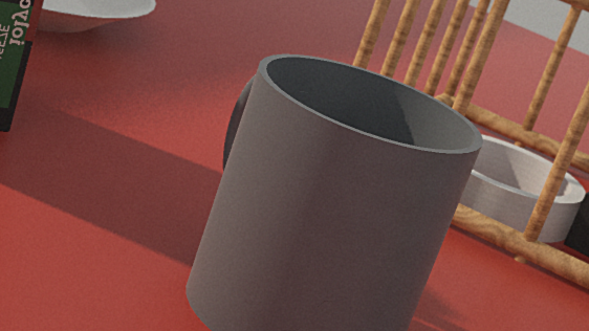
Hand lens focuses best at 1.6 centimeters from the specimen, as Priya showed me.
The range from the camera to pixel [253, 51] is 85 centimeters.
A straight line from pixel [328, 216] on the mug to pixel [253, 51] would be 43 centimeters long.
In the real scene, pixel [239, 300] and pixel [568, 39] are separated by 43 centimeters, point to point.
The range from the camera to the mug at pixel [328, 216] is 44 centimeters.
